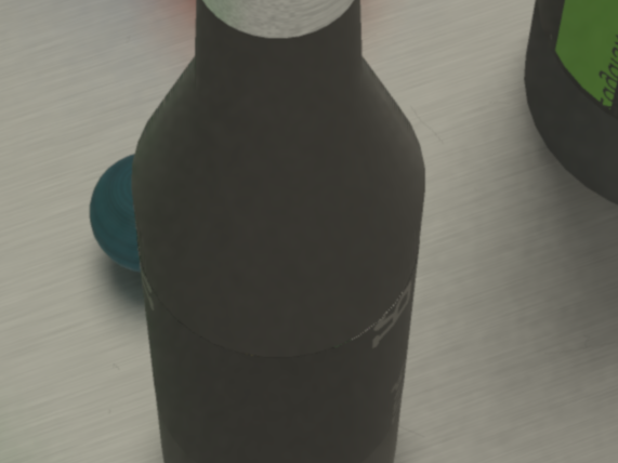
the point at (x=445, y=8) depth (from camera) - 667 mm
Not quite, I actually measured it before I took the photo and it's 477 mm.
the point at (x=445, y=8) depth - 477 mm
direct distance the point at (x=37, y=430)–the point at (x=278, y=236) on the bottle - 122 mm
